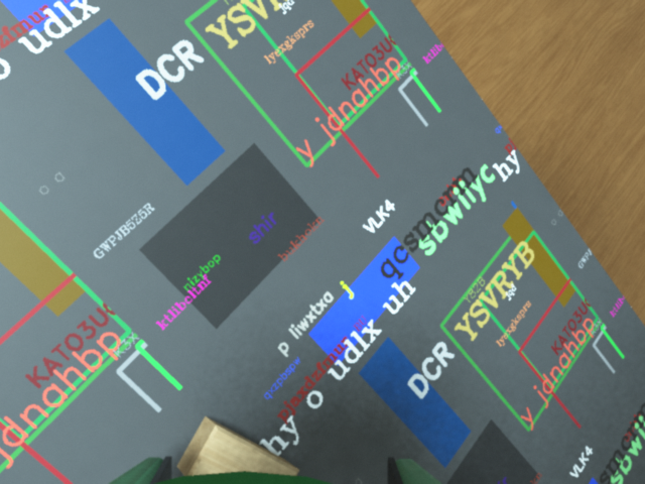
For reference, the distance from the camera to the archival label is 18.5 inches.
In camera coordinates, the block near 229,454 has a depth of 7.5 inches.
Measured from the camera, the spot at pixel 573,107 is 60.1 inches away.
